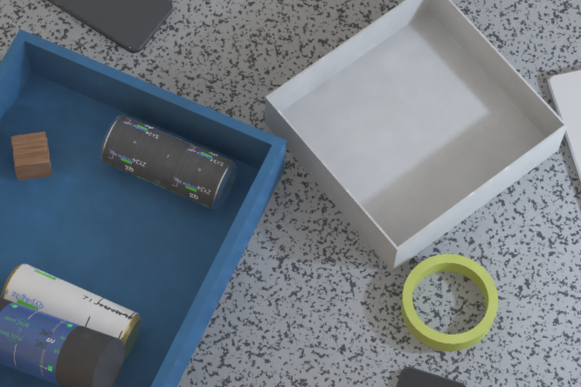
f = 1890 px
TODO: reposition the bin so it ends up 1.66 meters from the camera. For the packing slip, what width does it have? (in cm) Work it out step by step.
Distance ≈ 193.9 cm
Edge pixels: (322, 189), (502, 56)
Size in pixels = √((502 − 322)² + (189 − 56)²) = 224 px
True size = distance × size in pixels ÷ focal length = 193.9 × 224 ÷ 1890 = 23.0 cm
